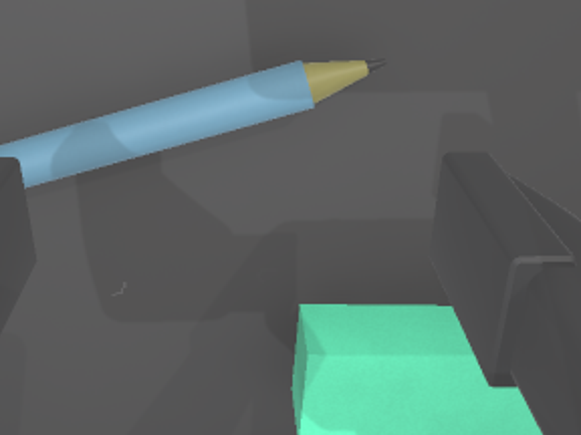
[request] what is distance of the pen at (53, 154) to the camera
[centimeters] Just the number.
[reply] 12.4
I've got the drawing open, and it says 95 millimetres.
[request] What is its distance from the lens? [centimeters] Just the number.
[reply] 9.5
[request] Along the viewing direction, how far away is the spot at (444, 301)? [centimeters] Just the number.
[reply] 12.8
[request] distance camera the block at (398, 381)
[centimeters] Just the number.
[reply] 11.9
